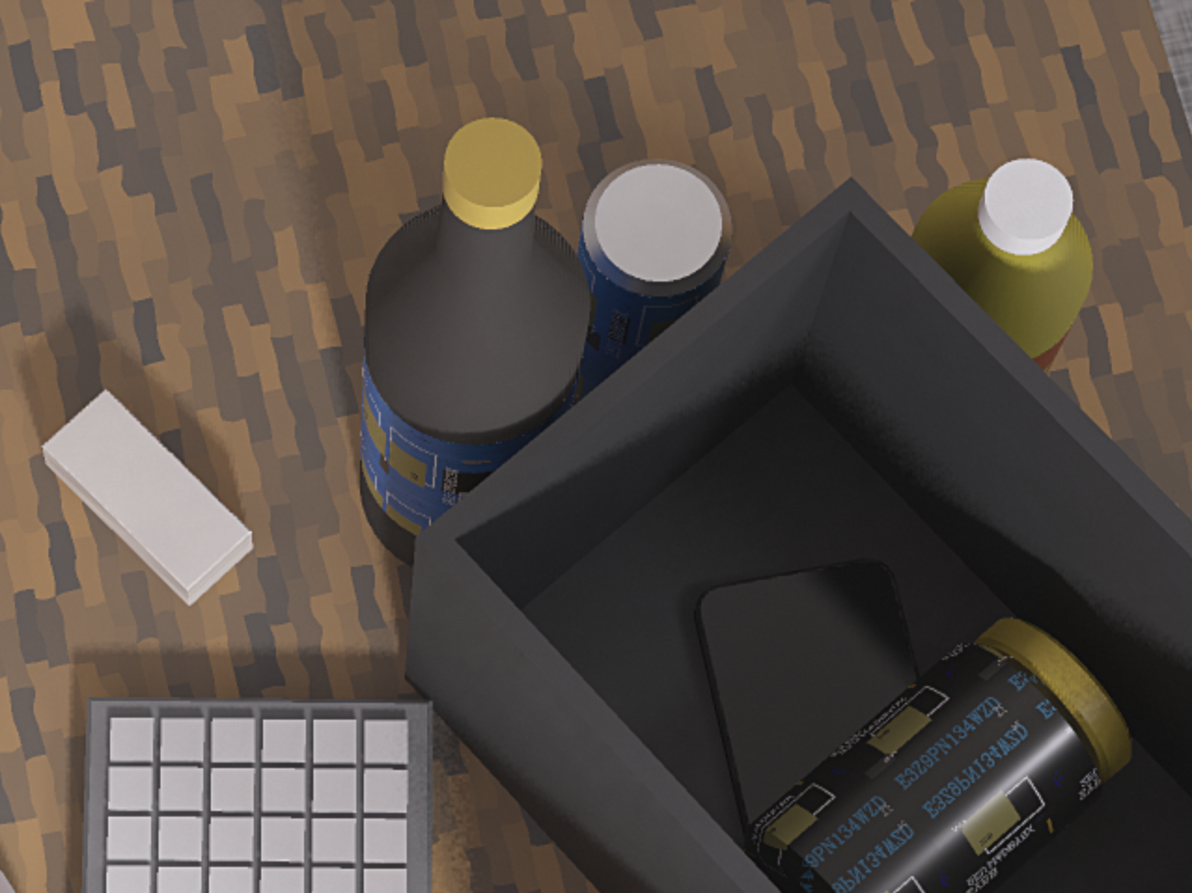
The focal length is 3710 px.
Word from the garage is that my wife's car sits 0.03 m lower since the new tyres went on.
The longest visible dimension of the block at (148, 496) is 0.08 m.
